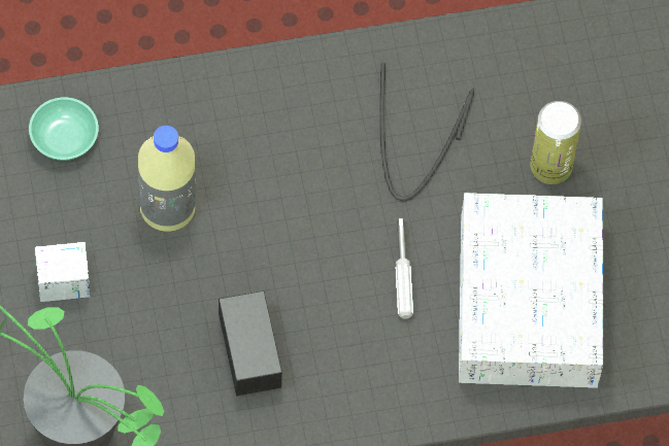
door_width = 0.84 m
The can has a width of 0.05 m.
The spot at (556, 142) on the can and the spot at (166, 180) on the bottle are 0.48 m apart.
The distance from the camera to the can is 4.79 m.
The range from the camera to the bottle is 4.75 m.
